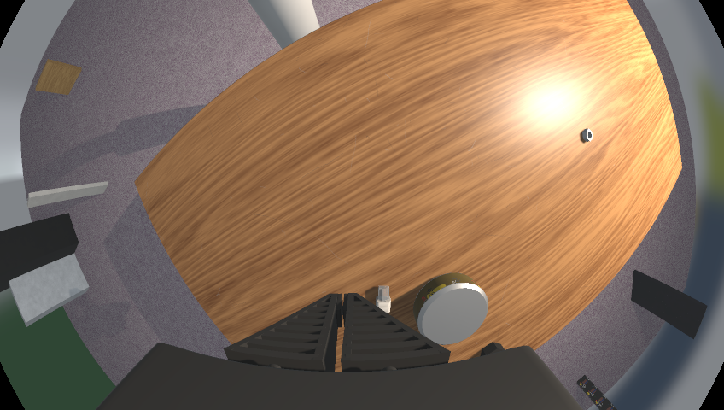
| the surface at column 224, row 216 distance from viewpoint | 0.253m |
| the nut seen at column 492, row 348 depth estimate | 0.271m |
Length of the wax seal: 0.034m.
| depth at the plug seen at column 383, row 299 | 0.254m |
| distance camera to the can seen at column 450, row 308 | 0.233m |
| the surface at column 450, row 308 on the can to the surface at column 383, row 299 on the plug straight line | 0.073m |
